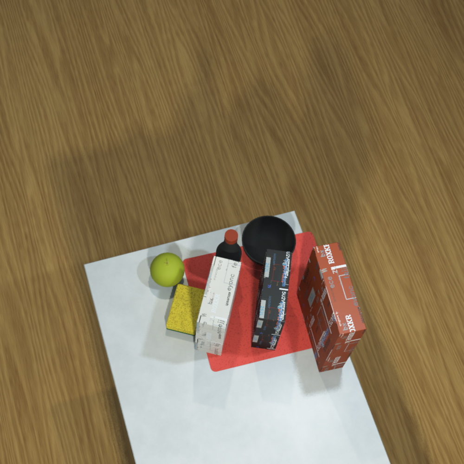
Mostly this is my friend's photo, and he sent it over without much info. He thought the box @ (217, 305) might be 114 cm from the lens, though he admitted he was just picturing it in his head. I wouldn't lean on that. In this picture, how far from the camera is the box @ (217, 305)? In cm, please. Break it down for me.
Actual size ≈ 6.7 cm
Edges: (201, 302), (231, 309)
Size in pixels = √((231 - 201)² + (309 - 302)²) = 31 px
Focal length ≈ 860 px
Distance from the camera = focal length · actual size / size in pixels = 860 · 6.7 / 31 = 185.9 cm
